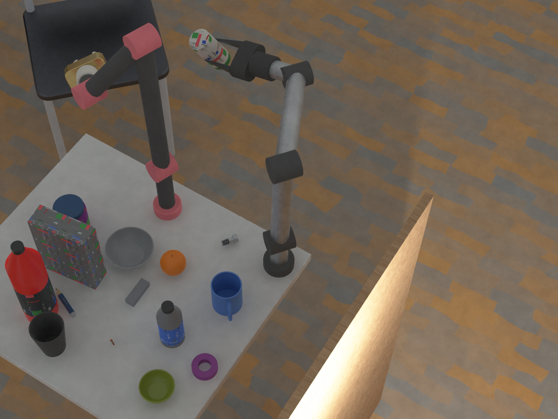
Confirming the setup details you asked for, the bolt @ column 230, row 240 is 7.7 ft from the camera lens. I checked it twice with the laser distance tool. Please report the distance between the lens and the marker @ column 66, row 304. Roughly 7.4 ft
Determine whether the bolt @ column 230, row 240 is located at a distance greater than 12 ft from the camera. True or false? False
